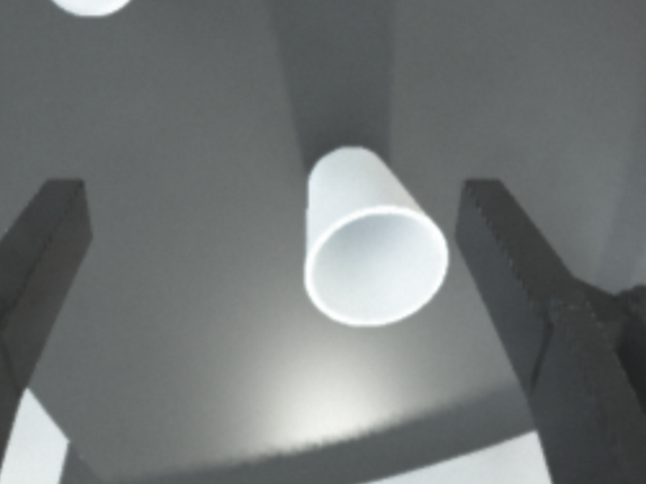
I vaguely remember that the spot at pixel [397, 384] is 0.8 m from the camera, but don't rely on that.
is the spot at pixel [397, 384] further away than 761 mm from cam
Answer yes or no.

No.

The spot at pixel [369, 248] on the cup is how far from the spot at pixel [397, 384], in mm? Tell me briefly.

Just about 206 mm.

